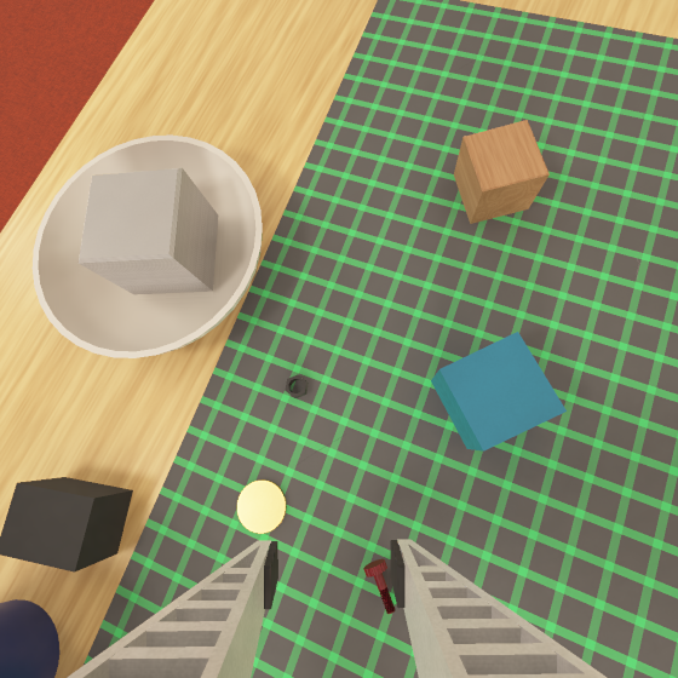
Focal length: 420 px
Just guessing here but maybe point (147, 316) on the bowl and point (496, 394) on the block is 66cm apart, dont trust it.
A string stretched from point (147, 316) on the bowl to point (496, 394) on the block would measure 17cm.
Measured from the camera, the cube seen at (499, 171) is 18cm away.
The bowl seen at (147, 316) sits 21cm from the camera.
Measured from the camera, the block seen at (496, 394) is 16cm away.
